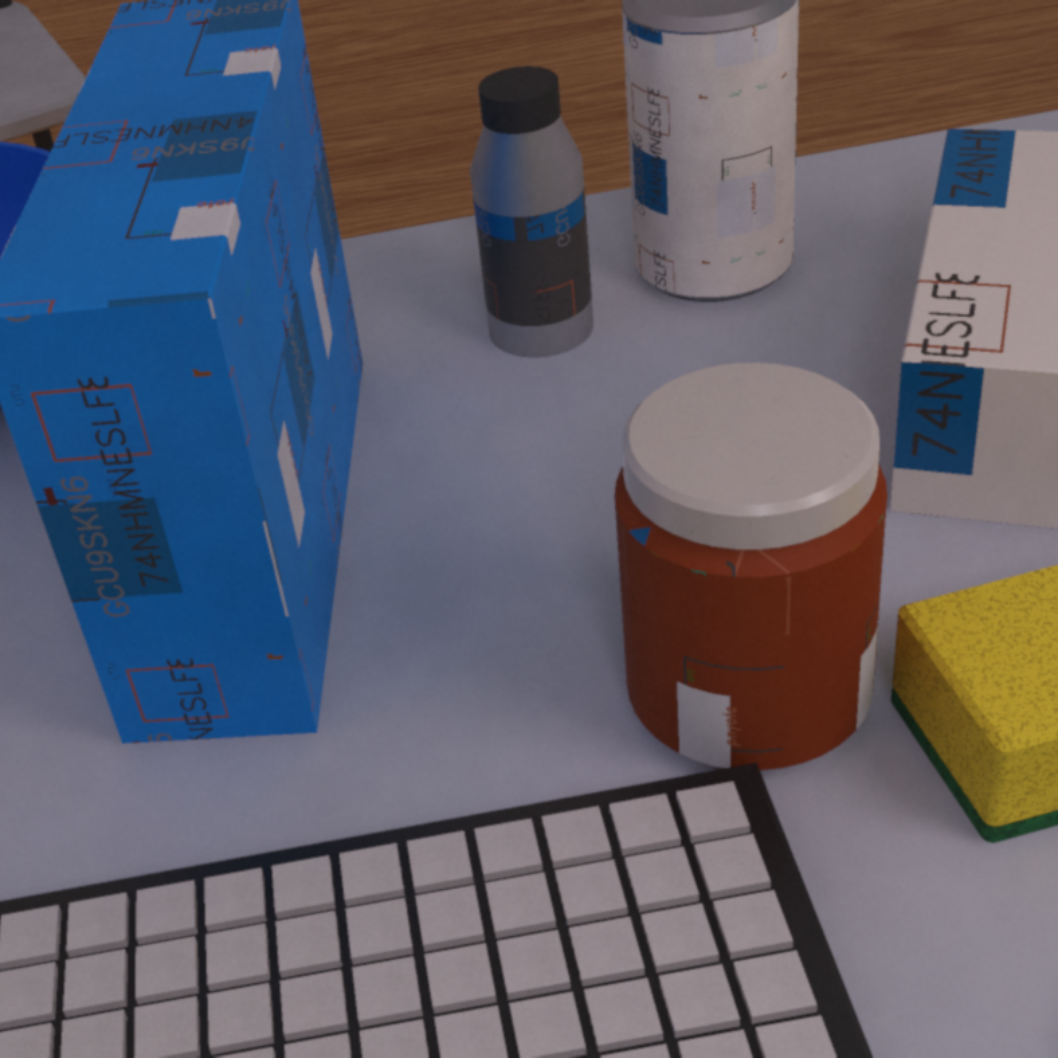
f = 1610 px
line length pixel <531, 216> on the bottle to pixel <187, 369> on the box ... 231 mm
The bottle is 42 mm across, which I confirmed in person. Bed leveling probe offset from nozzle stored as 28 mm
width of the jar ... 69 mm
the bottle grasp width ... 42 mm
